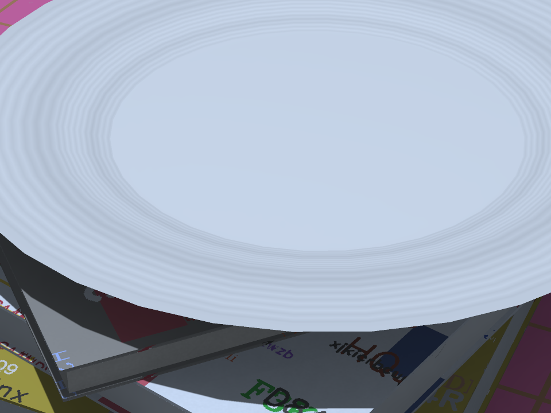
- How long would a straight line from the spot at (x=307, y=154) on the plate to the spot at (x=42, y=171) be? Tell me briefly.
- It's about 78 mm.
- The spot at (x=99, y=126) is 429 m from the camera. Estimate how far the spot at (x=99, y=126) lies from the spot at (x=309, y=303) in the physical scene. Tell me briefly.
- Somewhere around 113 mm.
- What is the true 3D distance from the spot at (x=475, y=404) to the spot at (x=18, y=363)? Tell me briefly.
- I'd say 126 mm.
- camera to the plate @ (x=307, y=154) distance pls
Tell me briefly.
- Roughly 419 mm from the viewpoint.
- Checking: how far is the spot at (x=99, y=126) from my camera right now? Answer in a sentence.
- About 429 mm, going by the photo. Is 429 m a typo?
